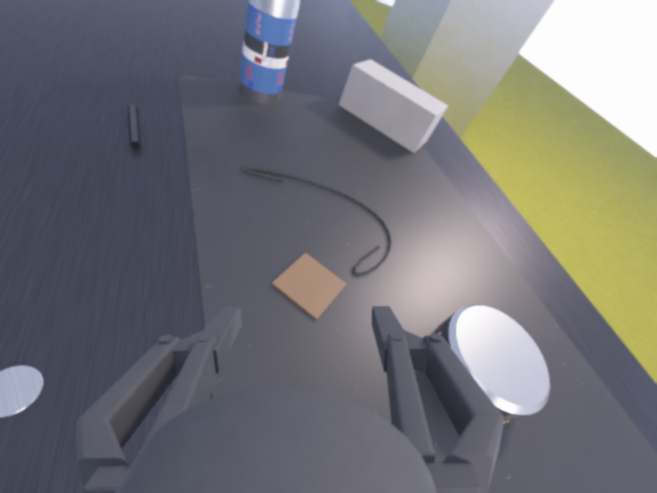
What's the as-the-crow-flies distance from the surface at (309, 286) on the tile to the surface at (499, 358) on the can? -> About 0.153 meters, straight-line.
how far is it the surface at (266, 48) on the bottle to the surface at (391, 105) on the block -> Roughly 0.183 meters in a straight line.
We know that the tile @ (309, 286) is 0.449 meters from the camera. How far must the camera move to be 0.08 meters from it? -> That comes to 0.369 meters.
